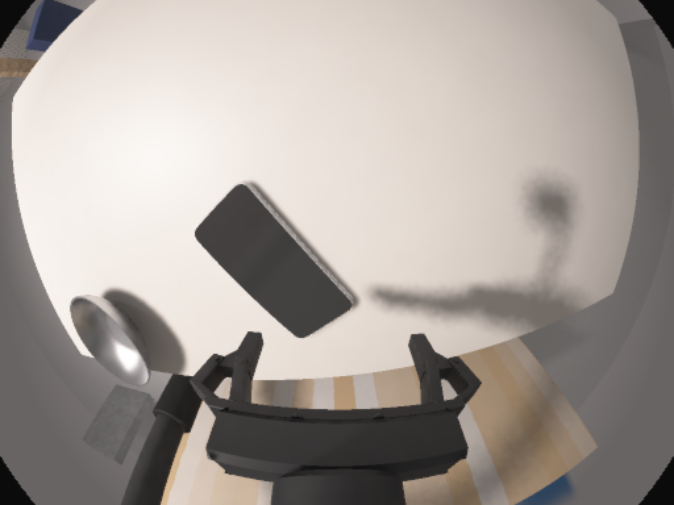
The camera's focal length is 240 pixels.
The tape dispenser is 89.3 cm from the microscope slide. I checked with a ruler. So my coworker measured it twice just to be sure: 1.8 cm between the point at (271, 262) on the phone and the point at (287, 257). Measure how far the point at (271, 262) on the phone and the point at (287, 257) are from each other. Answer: 1.8 cm
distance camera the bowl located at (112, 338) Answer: Approximately 29.5 cm
